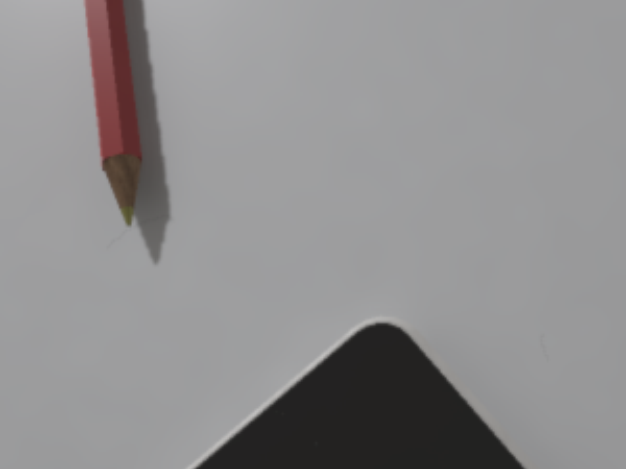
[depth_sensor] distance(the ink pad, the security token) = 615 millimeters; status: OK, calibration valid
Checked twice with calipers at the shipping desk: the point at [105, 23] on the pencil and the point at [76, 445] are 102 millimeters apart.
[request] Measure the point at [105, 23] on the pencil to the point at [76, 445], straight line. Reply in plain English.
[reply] That's given as 102 millimeters.
